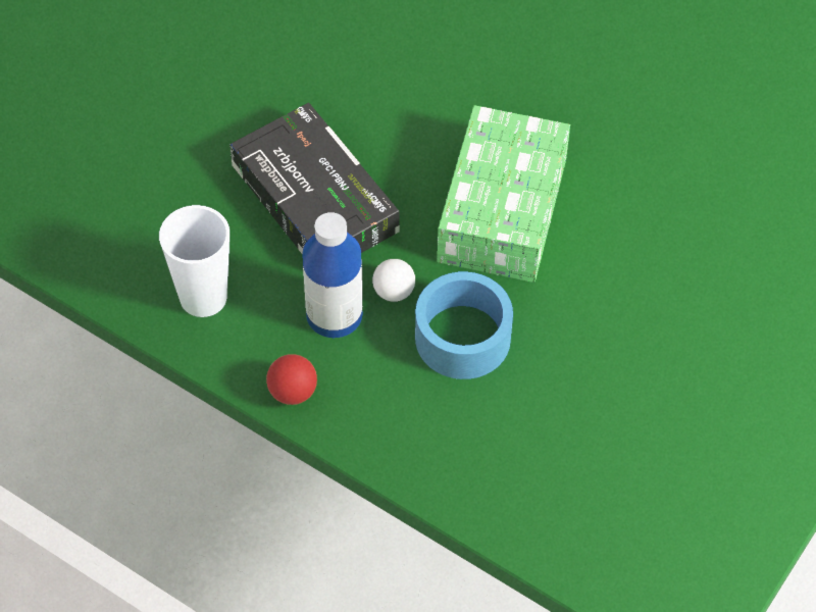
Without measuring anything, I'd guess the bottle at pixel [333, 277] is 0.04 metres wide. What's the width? ~0.06 metres
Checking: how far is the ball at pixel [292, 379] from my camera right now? ~1.98 metres
